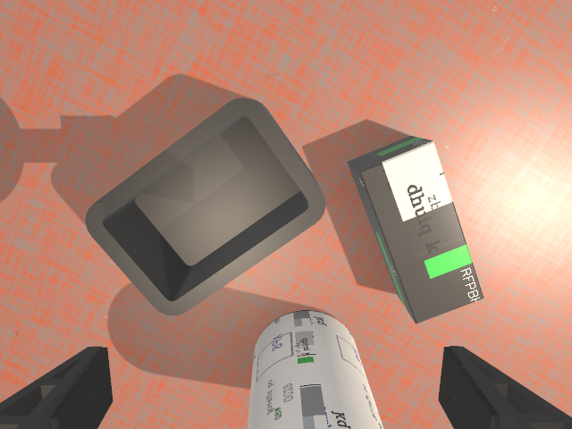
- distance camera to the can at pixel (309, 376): 20 centimeters.
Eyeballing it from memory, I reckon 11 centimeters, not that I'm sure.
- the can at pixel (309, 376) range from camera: 20 centimeters.
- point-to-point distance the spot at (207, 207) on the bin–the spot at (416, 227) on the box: 12 centimeters.
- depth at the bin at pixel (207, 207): 25 centimeters.
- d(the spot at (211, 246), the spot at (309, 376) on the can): 10 centimeters.
